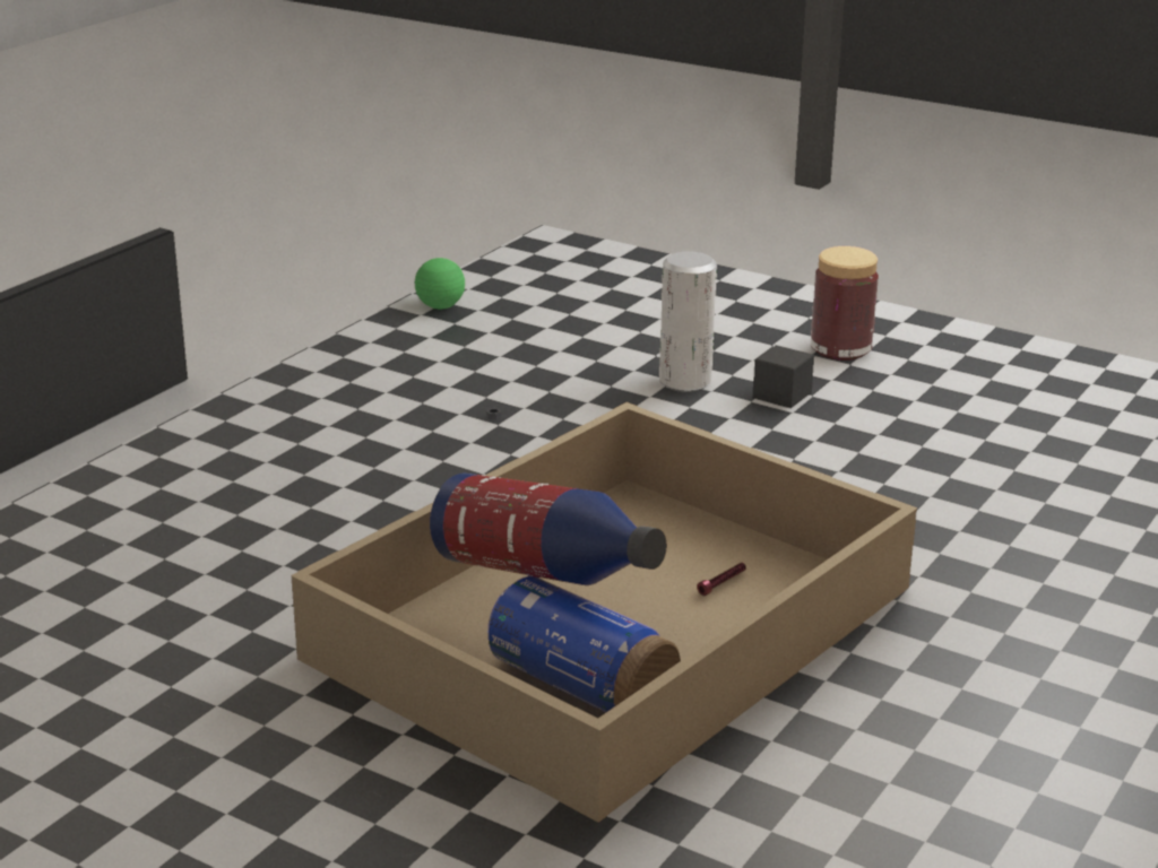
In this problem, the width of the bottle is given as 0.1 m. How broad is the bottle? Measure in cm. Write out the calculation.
Actual size ≈ 10.0 cm (your figure)
There's nothing to calculate: the width is 10.0 cm.
